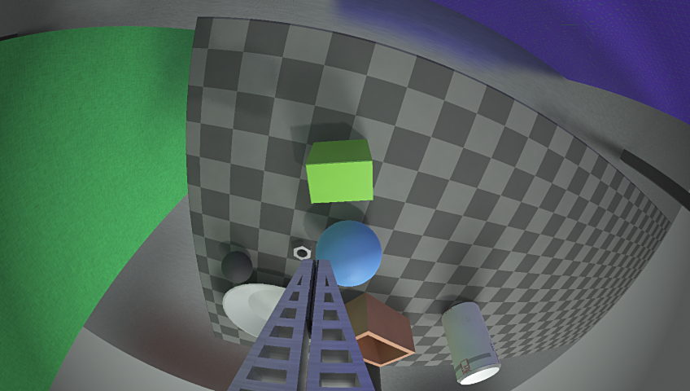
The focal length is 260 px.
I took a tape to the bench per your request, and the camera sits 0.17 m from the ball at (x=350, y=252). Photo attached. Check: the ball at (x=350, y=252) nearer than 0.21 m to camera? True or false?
true
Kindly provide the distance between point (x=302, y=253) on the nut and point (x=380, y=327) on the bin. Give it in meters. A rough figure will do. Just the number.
0.11
